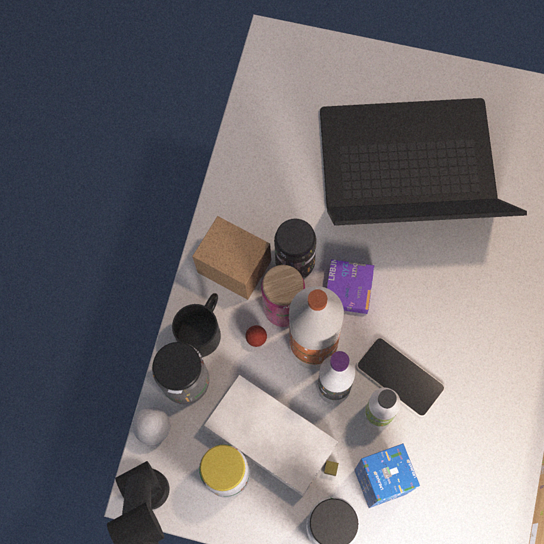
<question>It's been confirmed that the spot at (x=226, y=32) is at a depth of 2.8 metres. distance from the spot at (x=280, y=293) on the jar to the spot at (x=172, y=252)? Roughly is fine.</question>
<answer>1.1 metres</answer>
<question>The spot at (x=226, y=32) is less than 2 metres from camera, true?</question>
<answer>No</answer>
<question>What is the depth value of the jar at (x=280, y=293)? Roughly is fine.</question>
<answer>1.6 metres.</answer>
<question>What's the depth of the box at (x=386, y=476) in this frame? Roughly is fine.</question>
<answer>1.4 metres.</answer>
